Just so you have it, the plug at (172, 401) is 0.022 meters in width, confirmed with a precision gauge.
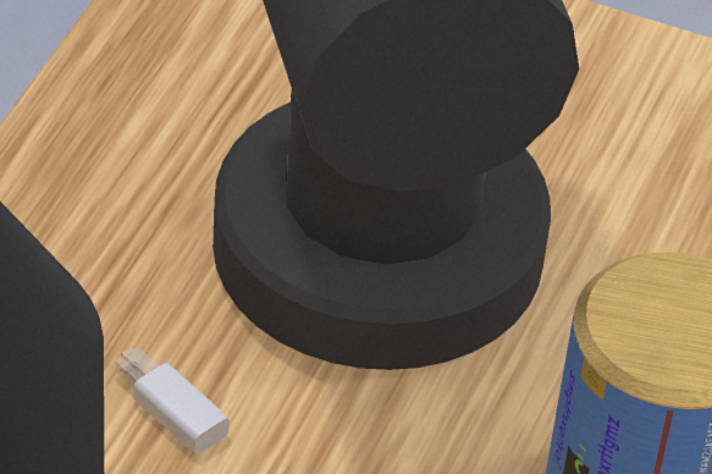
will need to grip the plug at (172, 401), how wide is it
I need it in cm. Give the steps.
Real size = 2.2 cm (from the question)
Answer: 2.2 cm
